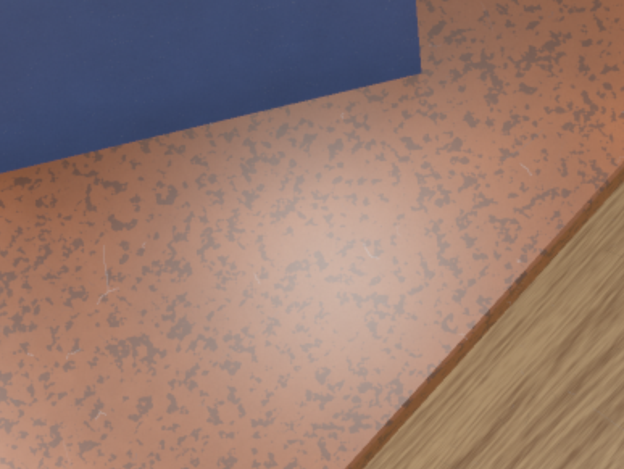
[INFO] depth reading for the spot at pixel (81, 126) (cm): 113.8
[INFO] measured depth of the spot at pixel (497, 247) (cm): 113
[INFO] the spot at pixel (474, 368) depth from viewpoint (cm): 191.8
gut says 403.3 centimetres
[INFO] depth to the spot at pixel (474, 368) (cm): 191.8
